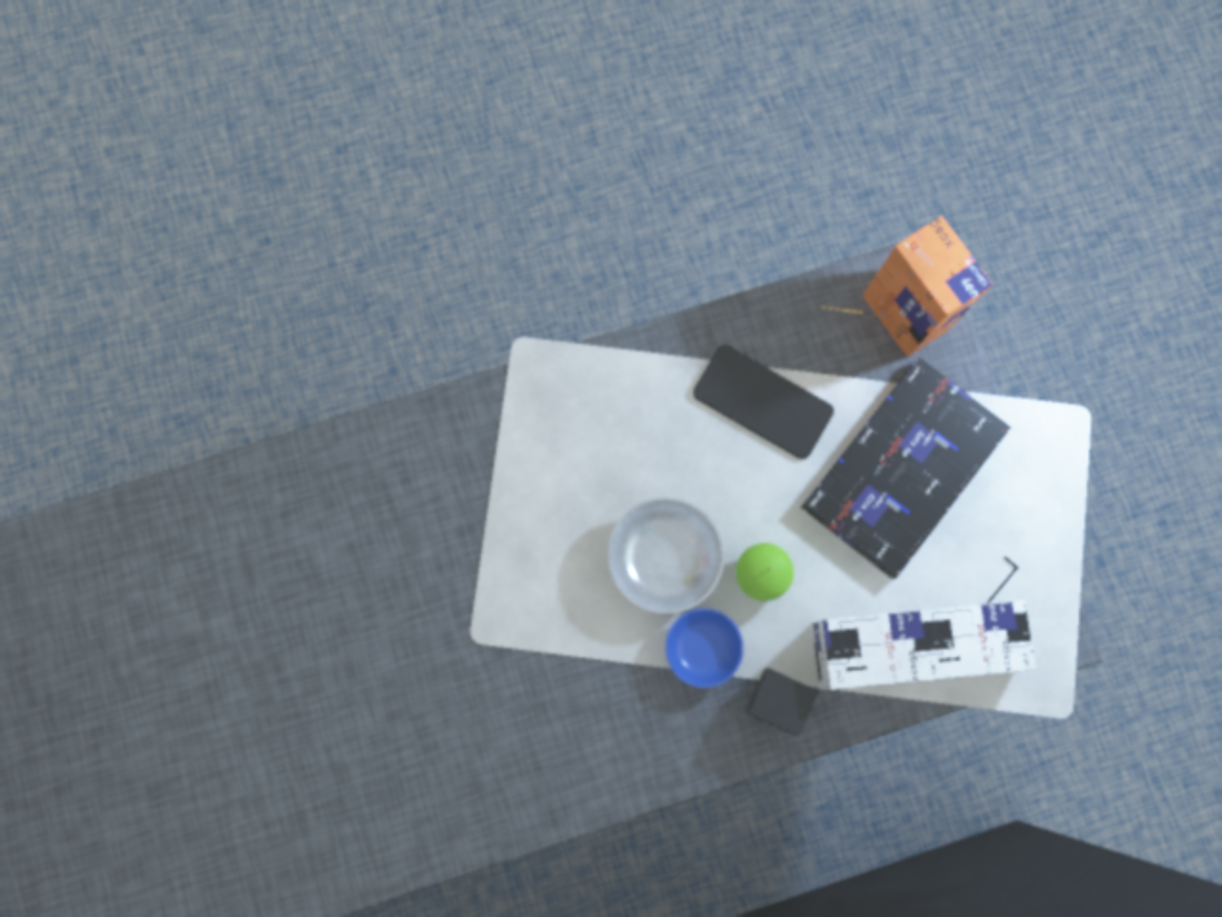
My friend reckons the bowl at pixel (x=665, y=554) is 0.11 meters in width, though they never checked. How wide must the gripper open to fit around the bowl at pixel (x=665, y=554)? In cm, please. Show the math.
Distance from the camera ≈ 141.7 cm
Endpoints: (608, 554), (722, 554)
Apparent span = 722 - 608 = 114 px
Focal length ≈ 1270 px
True span = distance from the camera × apparent span / focal length = 141.7 × 114 / 1270 = 12.7 cm
